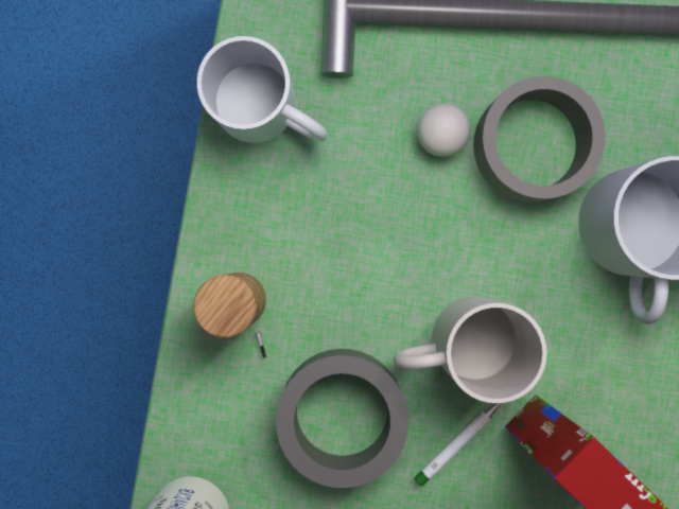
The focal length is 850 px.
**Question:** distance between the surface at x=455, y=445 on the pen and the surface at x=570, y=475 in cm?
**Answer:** 16.6cm

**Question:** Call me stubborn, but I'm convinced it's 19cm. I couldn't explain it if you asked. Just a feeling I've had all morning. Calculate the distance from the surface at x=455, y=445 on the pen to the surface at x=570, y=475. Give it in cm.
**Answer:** 16.6cm

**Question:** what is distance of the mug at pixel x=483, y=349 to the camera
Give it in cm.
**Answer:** 71.1cm

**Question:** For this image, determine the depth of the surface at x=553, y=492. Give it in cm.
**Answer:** 71.5cm

